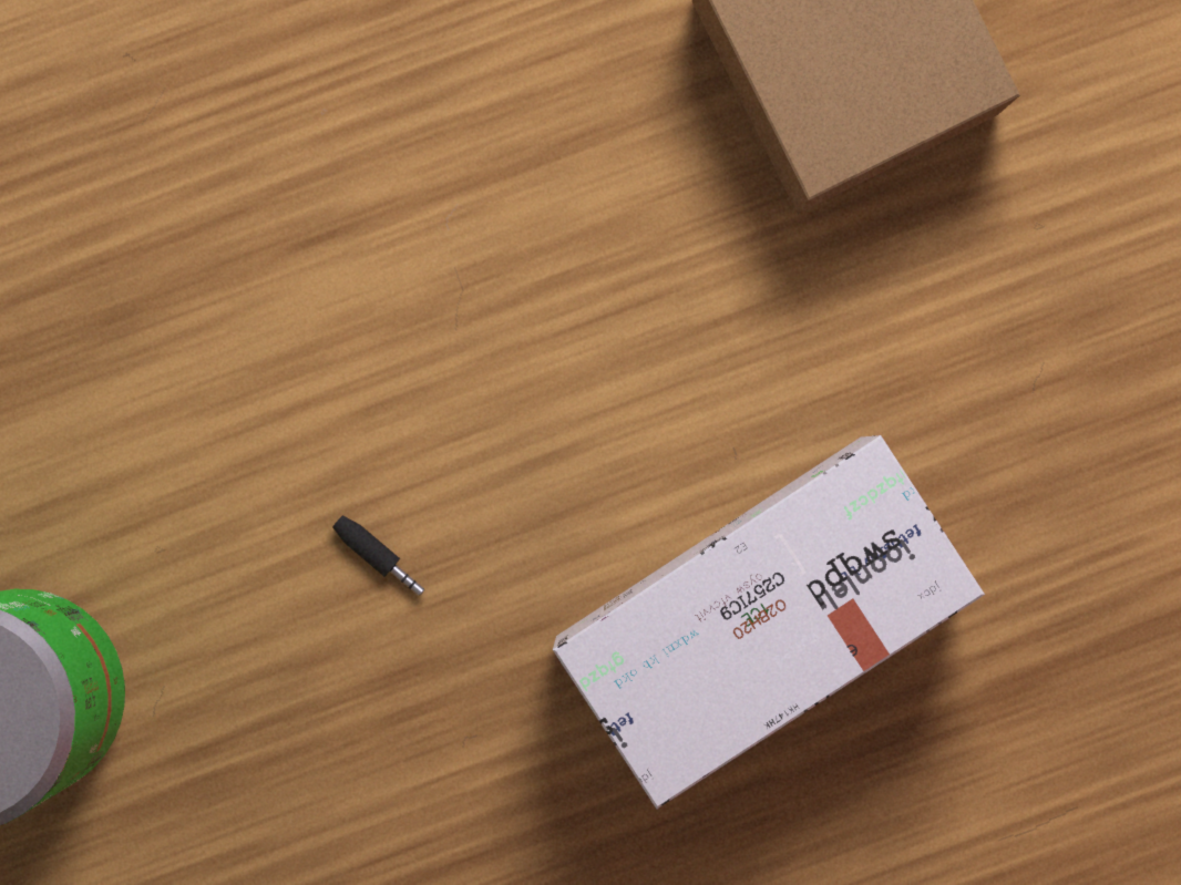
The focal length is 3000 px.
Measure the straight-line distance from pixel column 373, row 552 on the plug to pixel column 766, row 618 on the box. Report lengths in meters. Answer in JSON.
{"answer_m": 0.154}
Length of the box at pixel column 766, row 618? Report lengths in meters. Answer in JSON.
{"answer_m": 0.129}
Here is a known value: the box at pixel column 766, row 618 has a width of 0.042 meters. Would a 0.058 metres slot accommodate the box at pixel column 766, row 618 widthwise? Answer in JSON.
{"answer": true}
